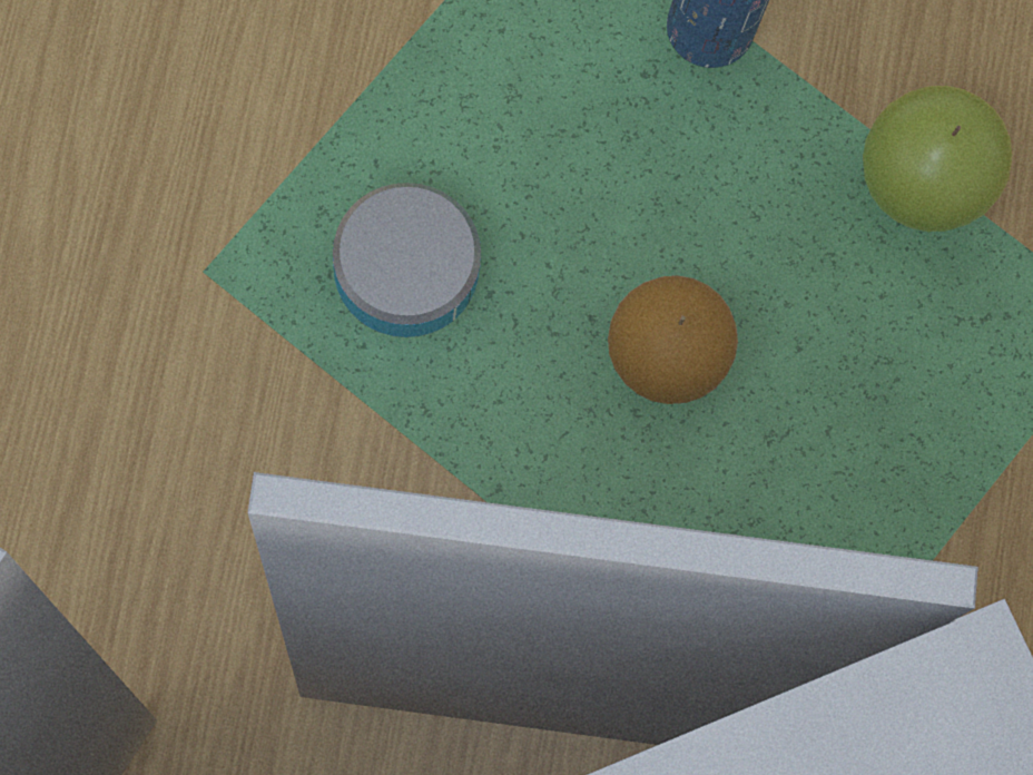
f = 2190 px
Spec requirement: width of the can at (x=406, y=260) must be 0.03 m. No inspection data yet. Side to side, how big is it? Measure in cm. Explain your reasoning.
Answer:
Depth ≈ 125.0 cm
Opposite edges: (333, 260), (480, 260)
Span in pixels = 480 - 333 = 147 px
True span = depth · span in pixels / focal length = 125.0 · 147 / 2190 = 8.4 cm
